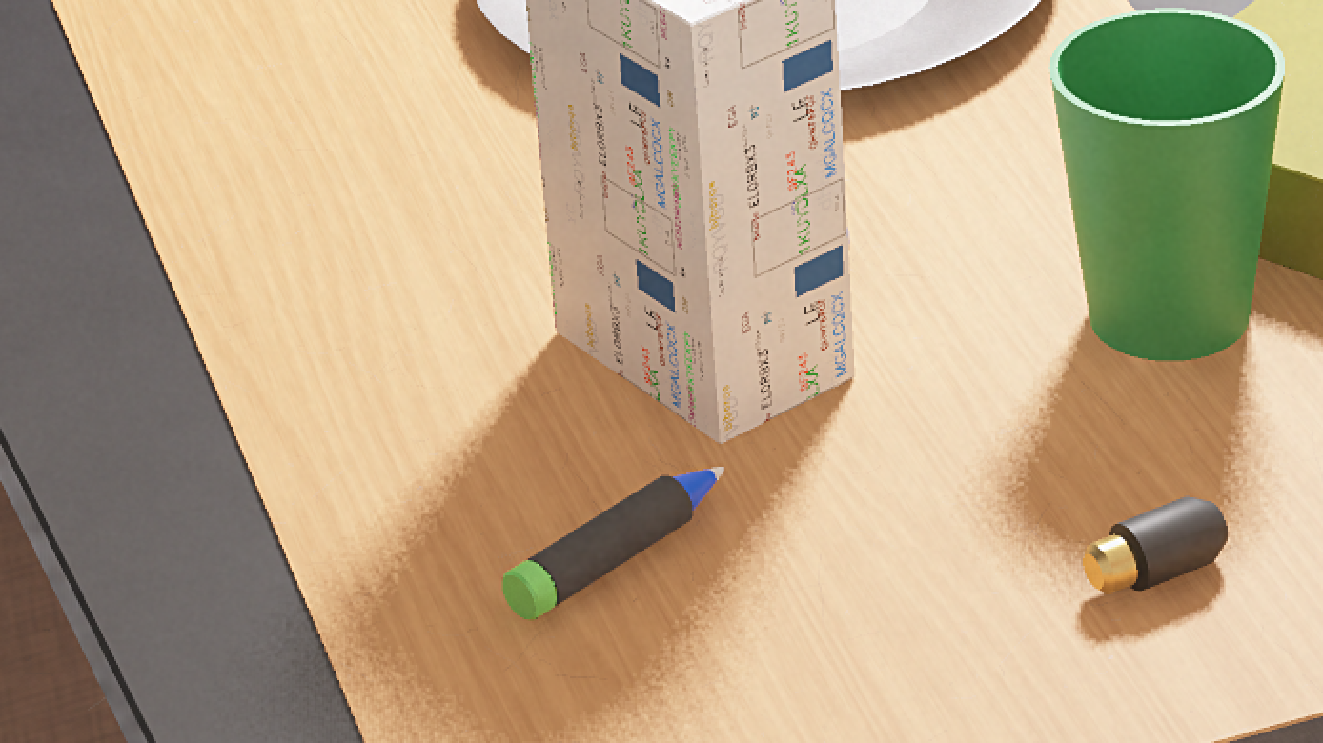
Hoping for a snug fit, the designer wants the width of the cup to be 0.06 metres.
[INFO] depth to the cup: 1.47 metres
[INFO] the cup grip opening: 0.07 metres
